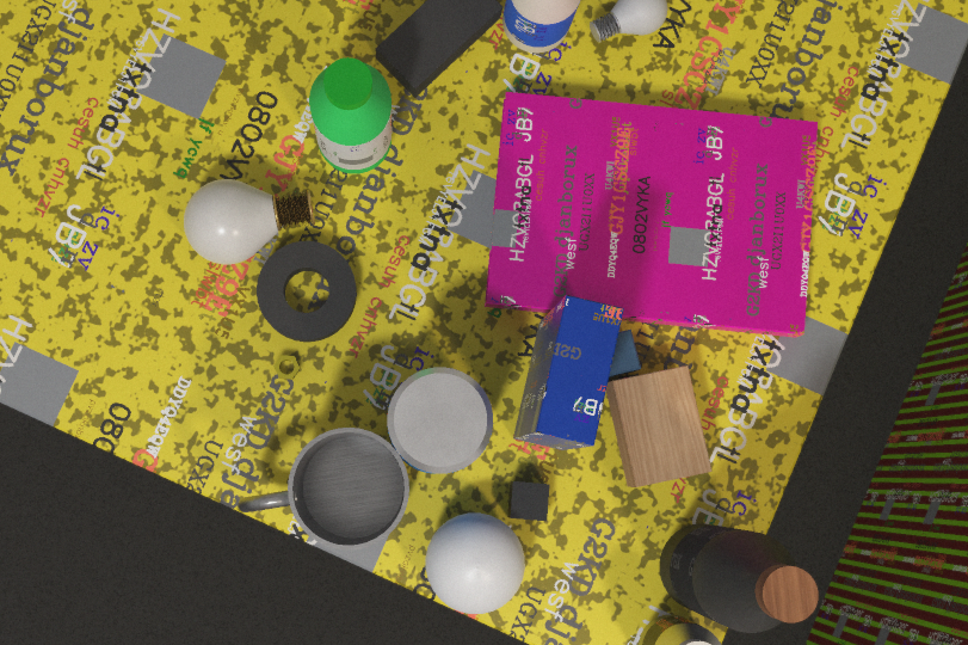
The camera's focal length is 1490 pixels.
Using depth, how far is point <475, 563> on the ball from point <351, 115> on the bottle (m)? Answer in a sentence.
That's roughly 0.299 metres.

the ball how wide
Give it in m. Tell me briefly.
Probably around 0.064 metres.

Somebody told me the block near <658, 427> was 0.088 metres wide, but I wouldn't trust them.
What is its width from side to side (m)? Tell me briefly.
Roughly 0.057 metres.

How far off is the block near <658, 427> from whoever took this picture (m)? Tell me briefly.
Maybe 1.003 metres.

